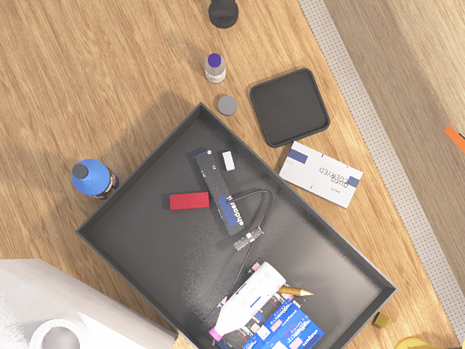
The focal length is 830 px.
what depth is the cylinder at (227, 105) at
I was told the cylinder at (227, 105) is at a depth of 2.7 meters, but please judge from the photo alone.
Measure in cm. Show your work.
Physical span ≈ 4.3 cm
Edge pixels: (218, 105), (236, 105)
Span in the image = 236 - 218 = 18 px
Distance from the camera = focal length × physical span / span in the image = 830 × 4.3 / 18 = 198.3 cm
